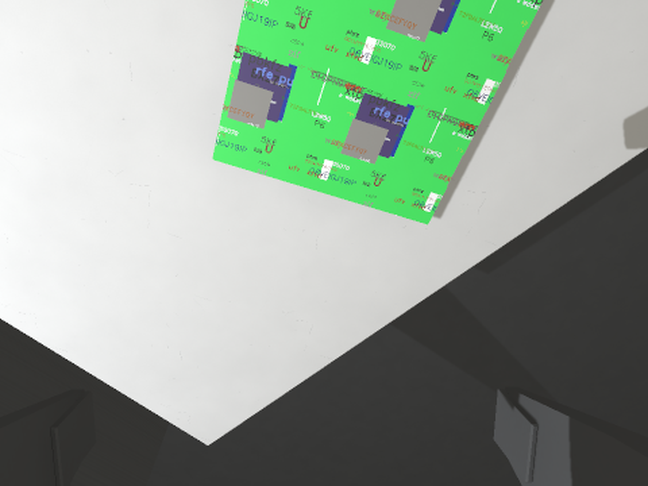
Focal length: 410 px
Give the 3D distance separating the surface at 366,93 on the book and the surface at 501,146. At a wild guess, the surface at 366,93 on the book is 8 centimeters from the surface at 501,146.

about 10 centimeters

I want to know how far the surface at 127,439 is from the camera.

about 50 centimeters

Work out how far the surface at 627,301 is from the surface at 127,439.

about 136 centimeters

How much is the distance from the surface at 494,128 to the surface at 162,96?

about 21 centimeters

